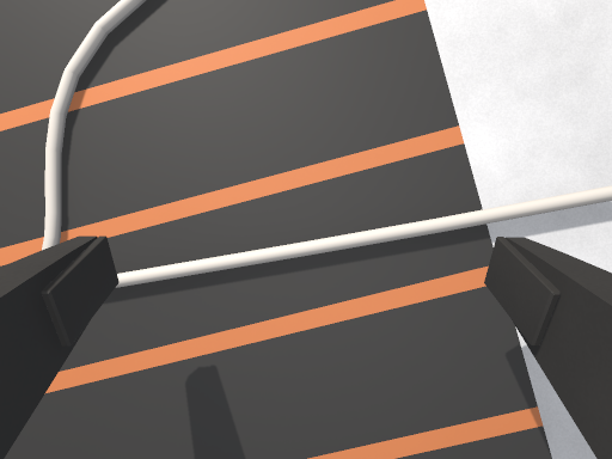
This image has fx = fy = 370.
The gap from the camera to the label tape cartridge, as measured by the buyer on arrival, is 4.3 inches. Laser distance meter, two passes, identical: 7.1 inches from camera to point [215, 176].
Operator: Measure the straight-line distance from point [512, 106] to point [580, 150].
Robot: 1.5 inches.
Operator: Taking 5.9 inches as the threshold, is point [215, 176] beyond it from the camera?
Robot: Yes.
